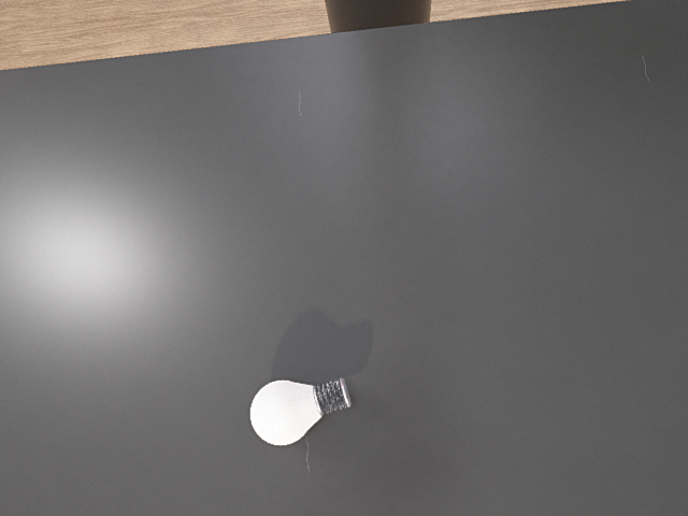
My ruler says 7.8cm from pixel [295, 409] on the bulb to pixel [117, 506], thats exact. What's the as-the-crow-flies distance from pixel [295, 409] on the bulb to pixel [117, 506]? 7.8cm.
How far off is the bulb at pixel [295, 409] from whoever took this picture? Around 16.8cm.
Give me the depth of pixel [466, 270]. Around 19.3cm.
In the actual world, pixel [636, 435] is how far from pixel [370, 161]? Around 13.5cm.
